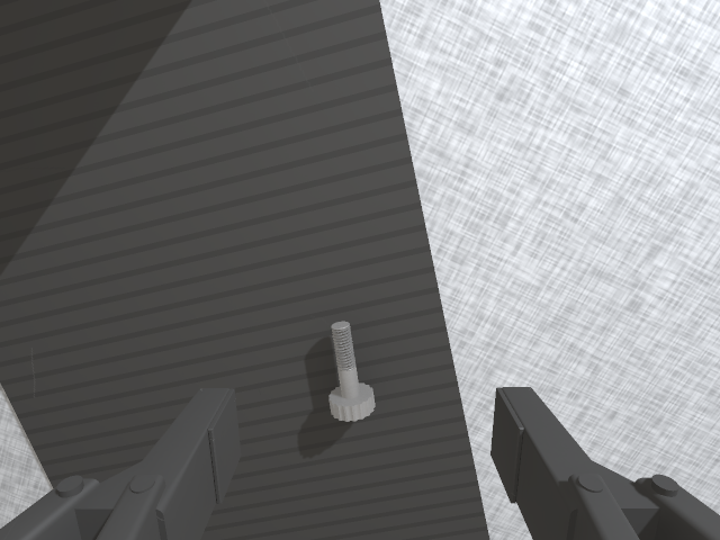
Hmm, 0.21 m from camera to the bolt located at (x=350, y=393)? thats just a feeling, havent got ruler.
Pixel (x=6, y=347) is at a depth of 0.242 m.
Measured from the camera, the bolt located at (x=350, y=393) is 0.223 m away.
